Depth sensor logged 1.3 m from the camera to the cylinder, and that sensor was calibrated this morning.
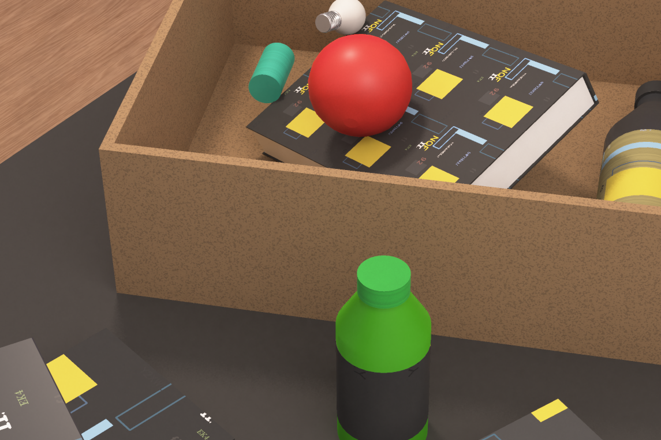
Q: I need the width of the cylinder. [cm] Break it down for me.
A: Depth: about 130.0 cm (your figure)
Endpoints: (256, 66), (286, 79)
Size in pixels = sqrt((286 - 256)^2 + (79 - 66)^2) = 33 px
Focal length: about 1740 px
Actual size = depth * size in pixels / focal length = 130.0 * 33 / 1740 = 2.5 cm
